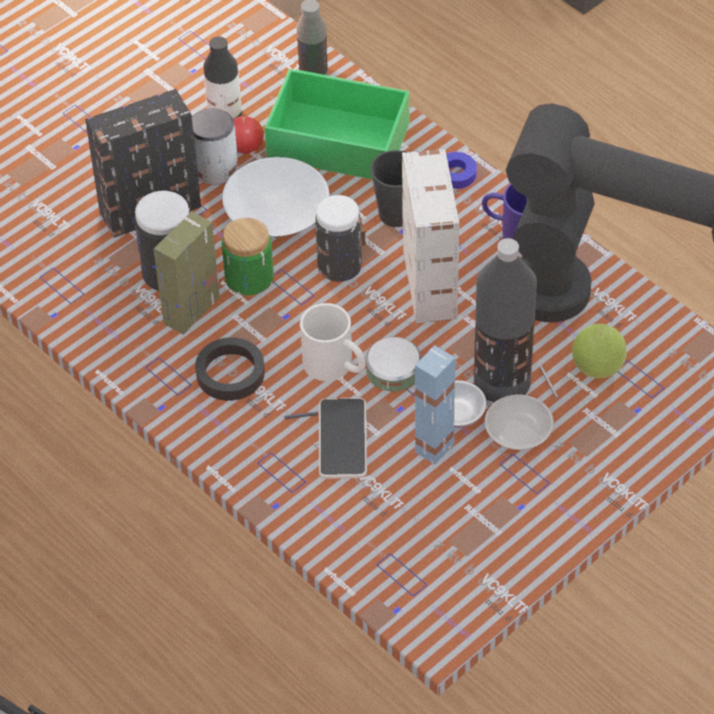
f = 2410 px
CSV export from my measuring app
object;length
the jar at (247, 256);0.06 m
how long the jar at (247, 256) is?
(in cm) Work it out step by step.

Actual size = 6.0 cm (from the question)
So the length is 6.0 cm.
